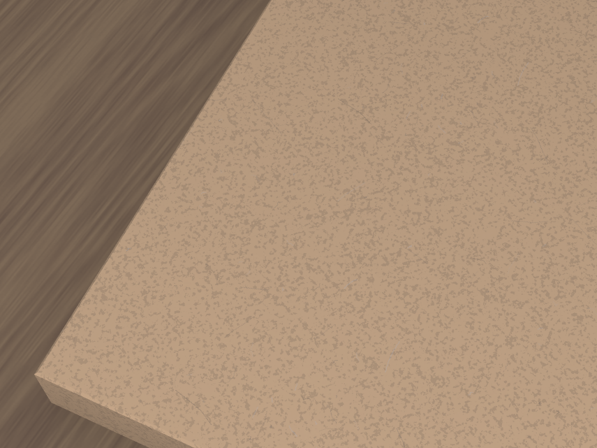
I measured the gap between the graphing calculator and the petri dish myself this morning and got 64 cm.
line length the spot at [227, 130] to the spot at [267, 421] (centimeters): 10
